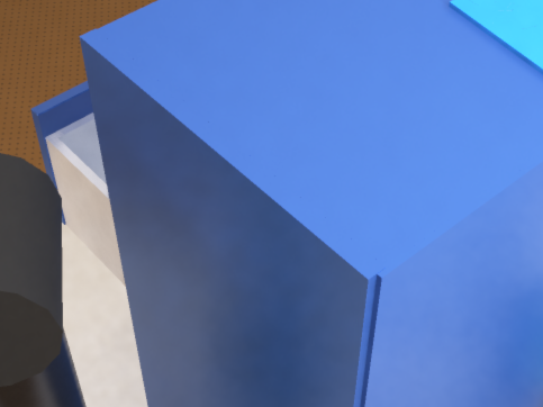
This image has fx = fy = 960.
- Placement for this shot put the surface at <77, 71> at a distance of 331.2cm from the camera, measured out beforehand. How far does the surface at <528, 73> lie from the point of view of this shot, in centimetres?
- 72.5cm
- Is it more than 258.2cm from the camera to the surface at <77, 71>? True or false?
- True
